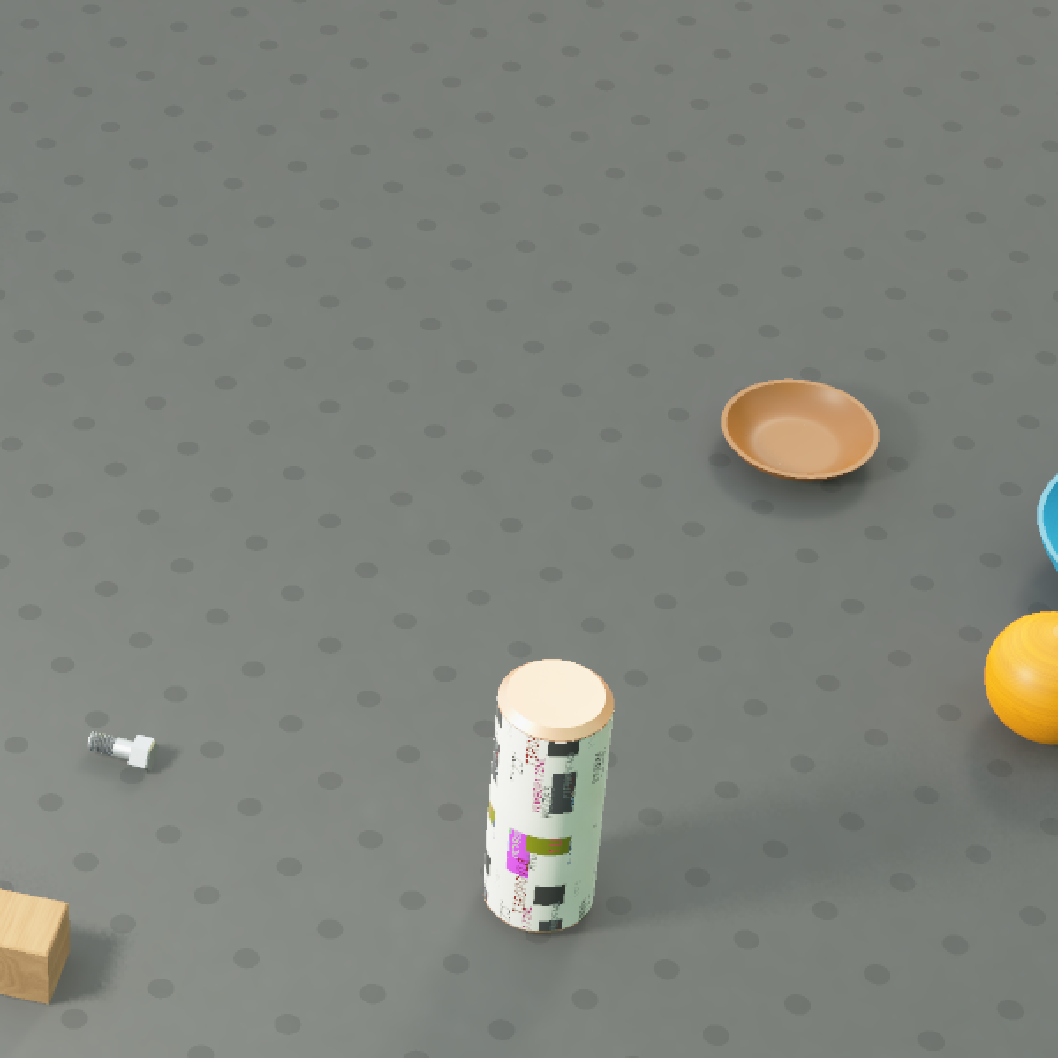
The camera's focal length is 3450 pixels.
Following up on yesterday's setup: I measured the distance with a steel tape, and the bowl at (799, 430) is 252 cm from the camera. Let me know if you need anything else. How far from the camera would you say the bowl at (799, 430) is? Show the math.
Distance = 252.0 cm (given)
Answer: 252.0 cm
